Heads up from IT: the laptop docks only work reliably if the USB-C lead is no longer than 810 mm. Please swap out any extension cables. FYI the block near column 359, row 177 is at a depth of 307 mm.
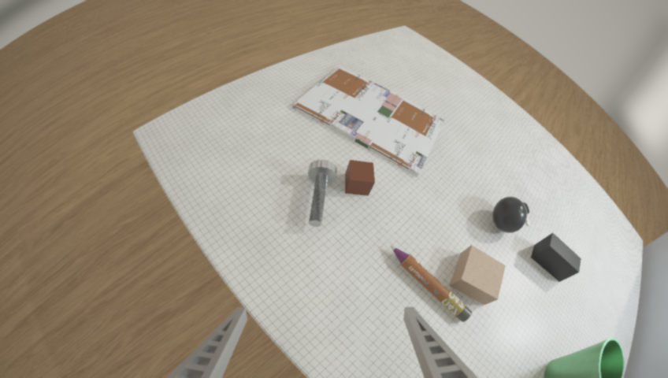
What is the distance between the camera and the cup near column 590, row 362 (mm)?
approx. 175 mm

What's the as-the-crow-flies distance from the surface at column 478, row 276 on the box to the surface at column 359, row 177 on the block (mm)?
approx. 163 mm

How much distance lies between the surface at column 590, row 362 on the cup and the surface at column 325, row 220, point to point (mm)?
approx. 323 mm

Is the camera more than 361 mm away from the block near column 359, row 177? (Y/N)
N

